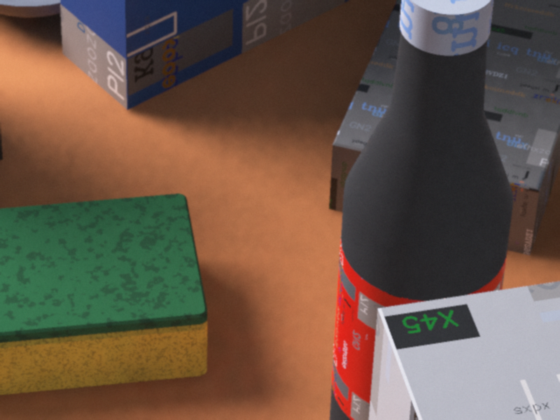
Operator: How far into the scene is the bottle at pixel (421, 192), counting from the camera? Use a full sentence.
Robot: The z-distance from the camera to the bottle at pixel (421, 192) is 31 inches.
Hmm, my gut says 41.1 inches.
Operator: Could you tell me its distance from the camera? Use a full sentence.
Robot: The range from the camera to the bottle at pixel (421, 192) is 31 inches.
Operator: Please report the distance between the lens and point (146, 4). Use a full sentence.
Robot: Point (146, 4) sits 40.3 inches from the camera.
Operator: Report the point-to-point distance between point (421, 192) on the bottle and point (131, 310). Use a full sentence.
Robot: The segment joining point (421, 192) on the bottle and point (131, 310) has a length of 6.8 inches.
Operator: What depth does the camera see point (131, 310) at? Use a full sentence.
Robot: Along the camera's viewing axis, point (131, 310) is 36 inches out.
